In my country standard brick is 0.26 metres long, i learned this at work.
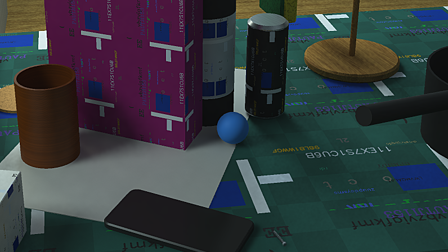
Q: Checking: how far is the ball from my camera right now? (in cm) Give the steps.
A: Real span: about 3.9 cm
Opposite edges: (216, 127), (248, 127)
Span in the image = 248 - 216 = 32 px
Focal length: about 780 px
Distance from the camera = focal length * real span / span in the image = 780 * 3.9 / 32 = 95.1 cm
